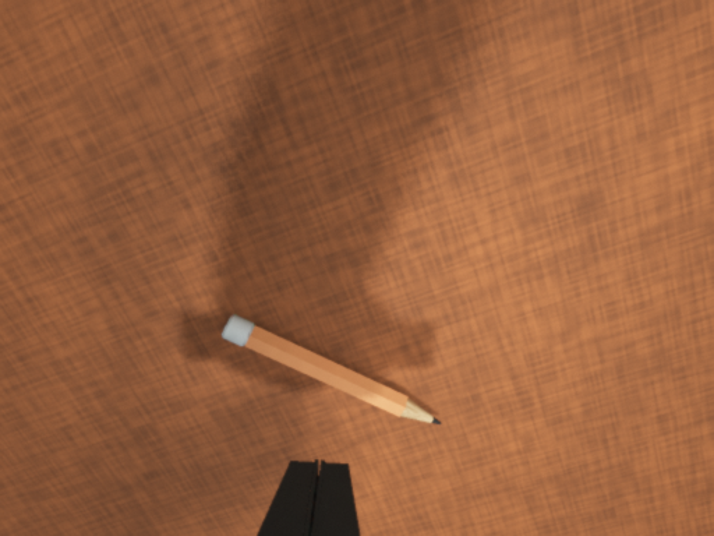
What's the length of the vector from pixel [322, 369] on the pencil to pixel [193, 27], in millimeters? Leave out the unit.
133
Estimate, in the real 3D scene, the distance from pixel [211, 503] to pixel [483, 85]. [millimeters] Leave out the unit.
223
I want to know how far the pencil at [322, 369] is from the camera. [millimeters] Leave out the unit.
183
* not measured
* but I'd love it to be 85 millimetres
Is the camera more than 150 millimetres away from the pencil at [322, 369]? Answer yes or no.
yes
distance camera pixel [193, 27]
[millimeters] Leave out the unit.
150
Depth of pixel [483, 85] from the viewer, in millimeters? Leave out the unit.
156
